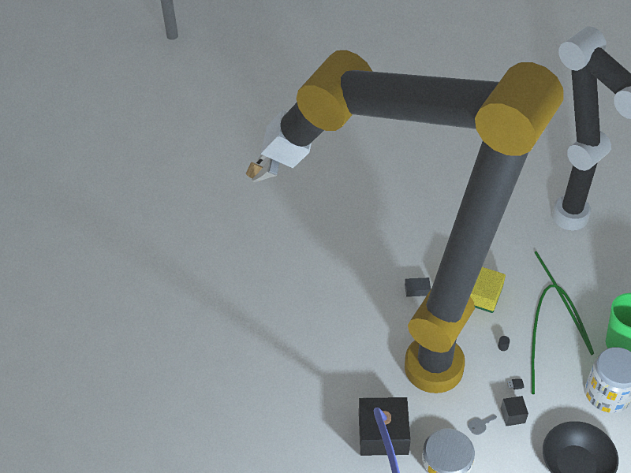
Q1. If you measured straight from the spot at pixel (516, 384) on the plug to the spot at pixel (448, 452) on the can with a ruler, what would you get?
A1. Measured in 3D, the distance from the spot at pixel (516, 384) on the plug to the spot at pixel (448, 452) on the can is 0.7 ft.

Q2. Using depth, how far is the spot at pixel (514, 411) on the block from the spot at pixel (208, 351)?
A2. Measured point to point, the spot at pixel (514, 411) on the block and the spot at pixel (208, 351) are 1.8 ft apart.

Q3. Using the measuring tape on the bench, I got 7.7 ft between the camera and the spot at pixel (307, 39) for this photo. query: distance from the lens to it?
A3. The camera is separated from the spot at pixel (307, 39) by 7.7 ft.

